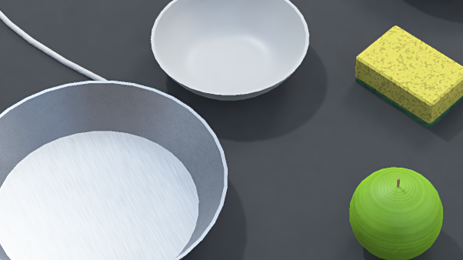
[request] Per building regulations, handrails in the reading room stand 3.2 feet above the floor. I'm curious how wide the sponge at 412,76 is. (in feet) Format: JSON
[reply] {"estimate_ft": 0.2}
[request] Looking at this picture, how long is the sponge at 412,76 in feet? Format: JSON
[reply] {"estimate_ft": 0.3}
